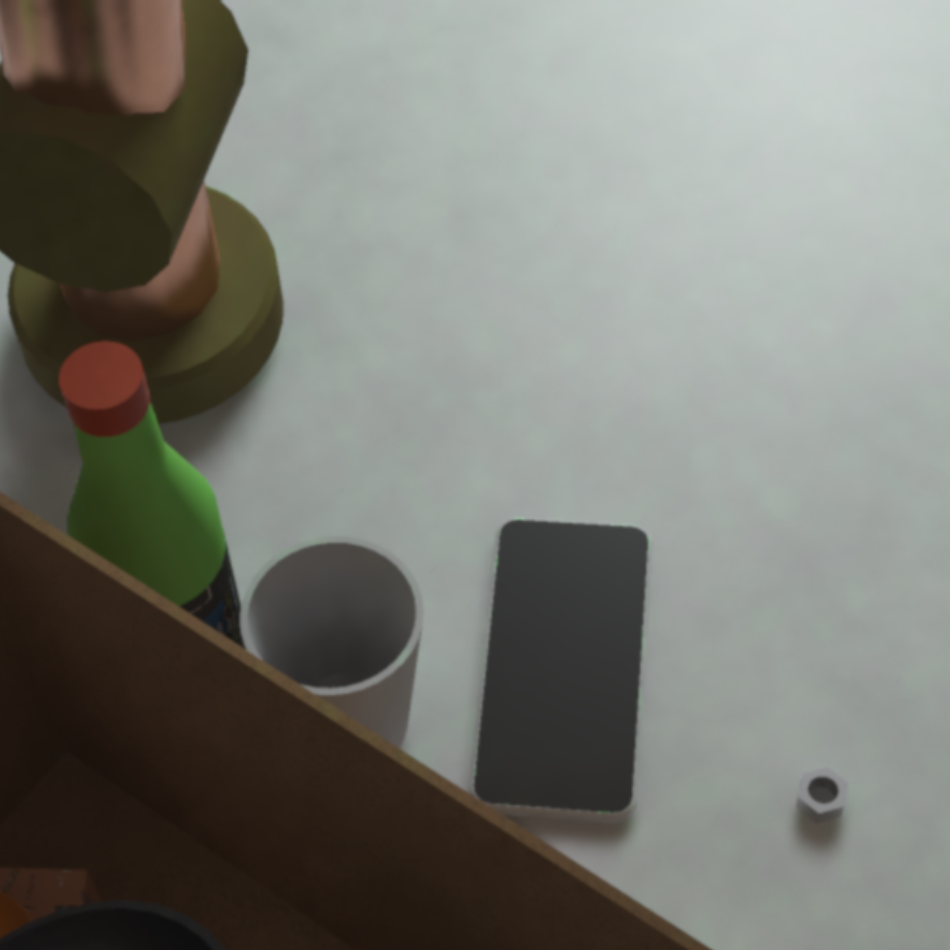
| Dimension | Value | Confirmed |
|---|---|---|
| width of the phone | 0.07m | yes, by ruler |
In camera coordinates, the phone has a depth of 0.93m.
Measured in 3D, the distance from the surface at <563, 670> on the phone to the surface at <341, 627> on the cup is 0.1m.
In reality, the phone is 0.07m wide.
